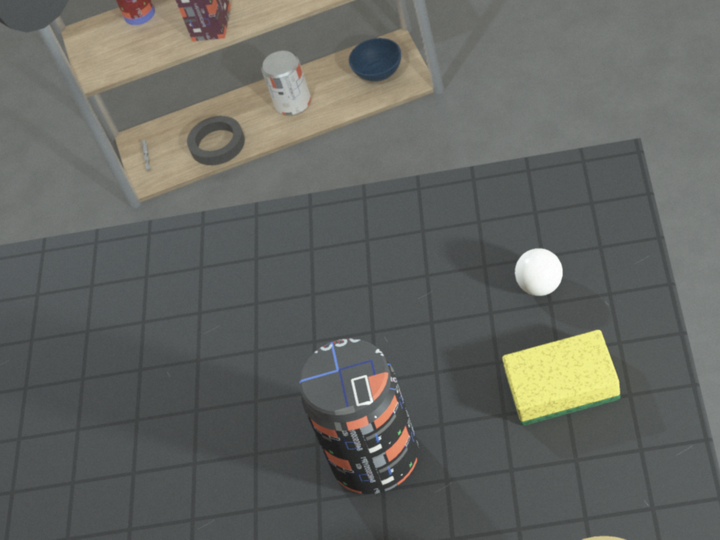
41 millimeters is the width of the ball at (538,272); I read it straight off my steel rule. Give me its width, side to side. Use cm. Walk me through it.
Real size = 4.1 cm (your figure)
Answer: 4.1 cm
